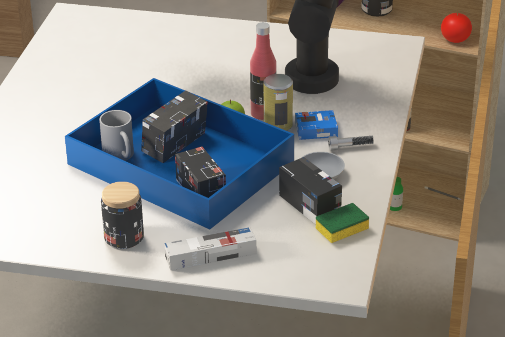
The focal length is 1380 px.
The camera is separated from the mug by 301 cm.
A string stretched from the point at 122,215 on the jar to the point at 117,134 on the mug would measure 31 cm.
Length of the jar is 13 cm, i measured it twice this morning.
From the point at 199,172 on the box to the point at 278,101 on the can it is 29 cm.
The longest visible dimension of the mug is 10 cm.
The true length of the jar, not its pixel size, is 13 cm.
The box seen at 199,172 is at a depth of 278 cm.
